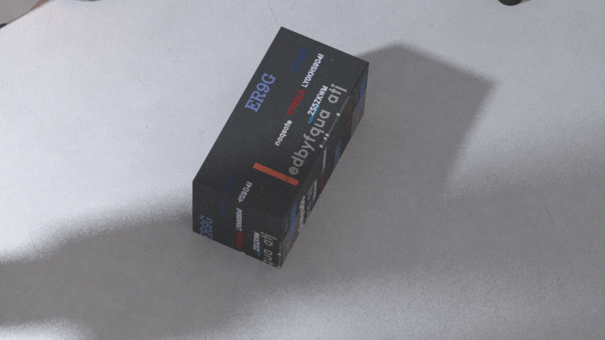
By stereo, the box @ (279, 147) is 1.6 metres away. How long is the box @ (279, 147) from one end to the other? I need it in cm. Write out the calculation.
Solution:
Distance from the camera = 160.0 cm (as stated)
Opposite edges: (225, 245), (332, 47)
Span in the image = √((332 - 225)² + (245 - 47)²) = 225 px
Focal length ≈ 2500 px
Real span = distance from the camera × span in the image / focal length = 160.0 × 225 / 2500 = 14.4 cm
